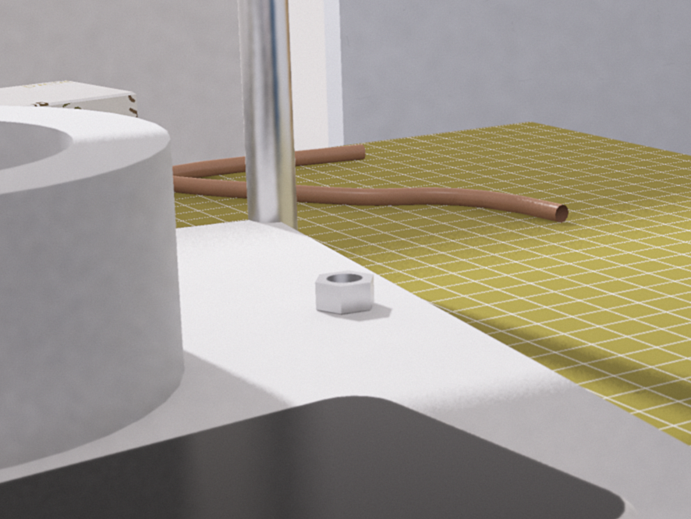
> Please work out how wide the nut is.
1.3 cm.
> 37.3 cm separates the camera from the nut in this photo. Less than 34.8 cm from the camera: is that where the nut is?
Nope.
